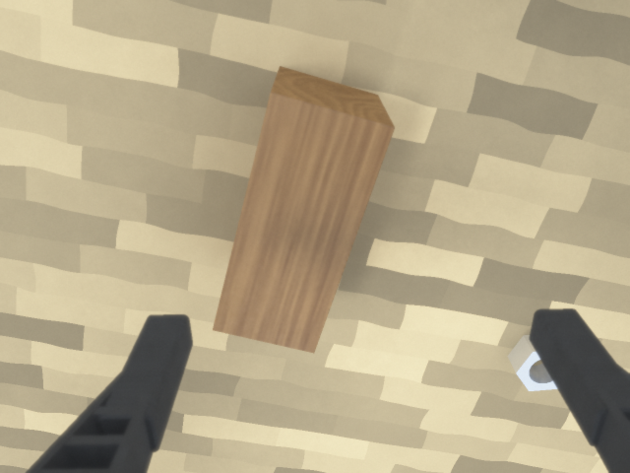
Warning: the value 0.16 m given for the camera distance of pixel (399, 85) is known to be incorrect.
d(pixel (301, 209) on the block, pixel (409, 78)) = 0.08 m.
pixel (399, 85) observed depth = 0.22 m.
